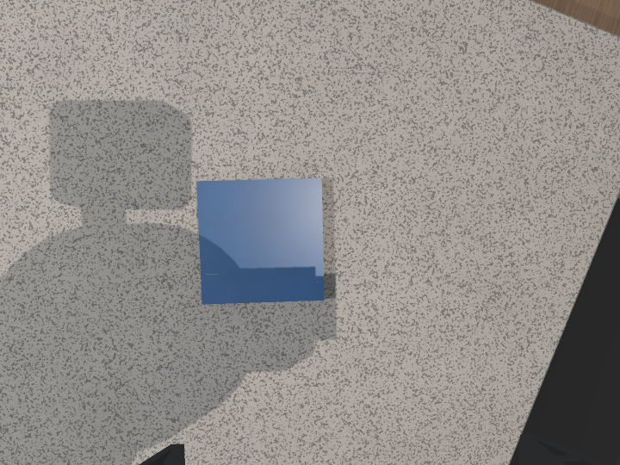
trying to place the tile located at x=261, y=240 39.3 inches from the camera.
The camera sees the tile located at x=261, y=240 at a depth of 12.1 inches.
